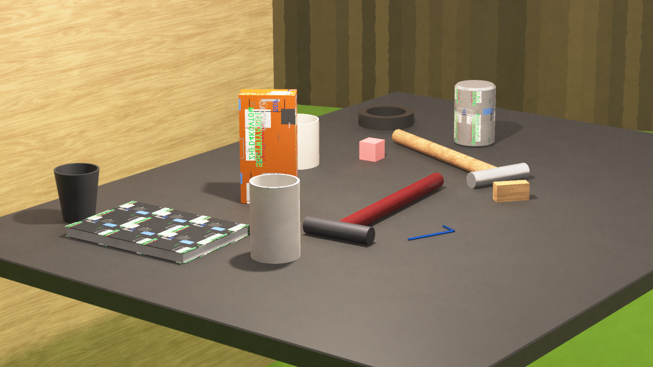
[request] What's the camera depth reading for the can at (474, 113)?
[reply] approx. 9.3 feet
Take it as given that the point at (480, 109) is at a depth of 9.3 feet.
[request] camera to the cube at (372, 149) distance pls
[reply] approx. 9.1 feet
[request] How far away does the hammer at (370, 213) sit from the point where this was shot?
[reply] approx. 7.9 feet
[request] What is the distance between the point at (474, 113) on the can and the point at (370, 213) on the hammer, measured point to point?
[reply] approx. 1.6 feet
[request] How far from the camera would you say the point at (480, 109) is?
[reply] 9.3 feet
